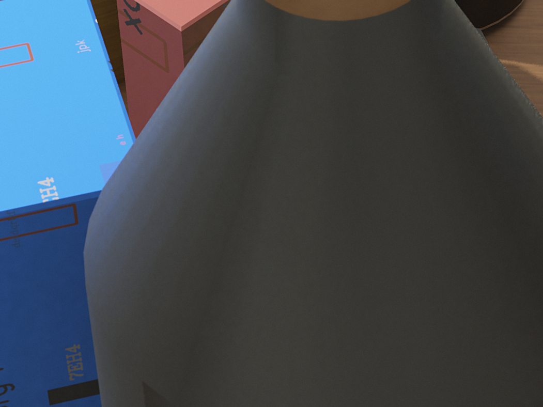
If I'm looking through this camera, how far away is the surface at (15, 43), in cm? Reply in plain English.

48.6 cm or so.

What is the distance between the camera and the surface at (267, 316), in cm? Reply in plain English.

38.1 cm.

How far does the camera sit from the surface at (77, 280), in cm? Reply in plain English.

Estimated at 47 cm.

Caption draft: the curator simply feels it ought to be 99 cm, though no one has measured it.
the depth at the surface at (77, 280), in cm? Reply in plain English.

It's 47 cm away.

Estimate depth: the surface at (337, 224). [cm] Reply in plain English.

It's about 37.4 cm away.

